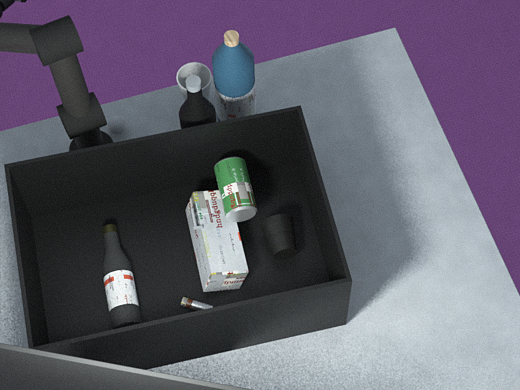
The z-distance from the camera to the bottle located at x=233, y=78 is 2.2 m.
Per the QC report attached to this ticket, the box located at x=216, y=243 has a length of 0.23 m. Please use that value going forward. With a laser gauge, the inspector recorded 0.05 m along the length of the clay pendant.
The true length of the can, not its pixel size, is 0.15 m.
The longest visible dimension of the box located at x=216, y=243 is 0.23 m.
